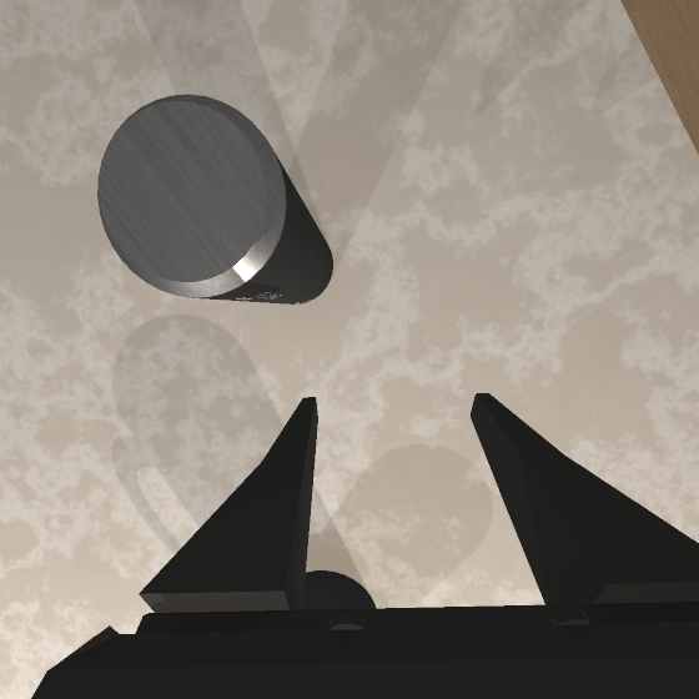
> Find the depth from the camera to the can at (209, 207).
Looks like 0.081 metres.
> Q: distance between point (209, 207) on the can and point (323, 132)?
0.161 metres or so.
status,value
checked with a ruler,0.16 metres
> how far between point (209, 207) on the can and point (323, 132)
You said it's 0.16 metres.
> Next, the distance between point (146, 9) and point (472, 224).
Straight line: 0.249 metres.
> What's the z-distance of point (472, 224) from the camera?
That's 0.204 metres.
